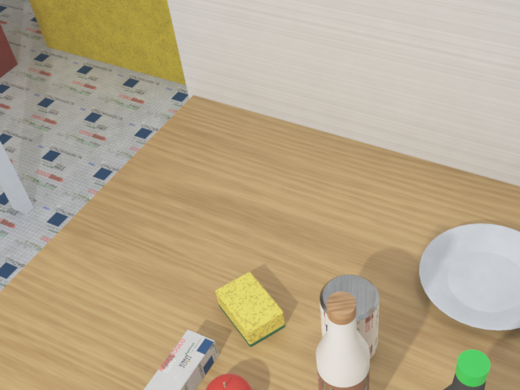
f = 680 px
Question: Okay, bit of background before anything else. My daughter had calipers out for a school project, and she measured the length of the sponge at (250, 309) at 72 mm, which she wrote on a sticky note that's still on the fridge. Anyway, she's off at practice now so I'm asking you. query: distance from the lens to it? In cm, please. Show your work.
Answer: True span ≈ 7.2 cm (given)
Opposite edges: (230, 282), (271, 335)
Span in the image = √((271 - 230)² + (335 - 282)²) = 67 px
Depth = focal length × true span / span in the image = 680 × 7.2 / 67 = 73.1 cm
